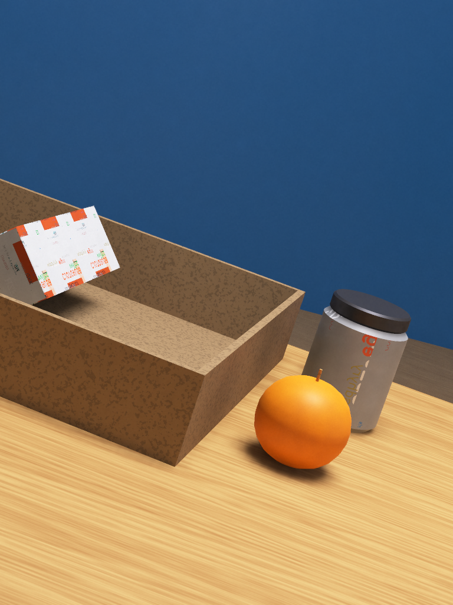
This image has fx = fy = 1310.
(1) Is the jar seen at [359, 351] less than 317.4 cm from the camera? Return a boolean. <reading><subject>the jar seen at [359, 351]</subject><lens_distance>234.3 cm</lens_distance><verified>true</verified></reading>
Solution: True
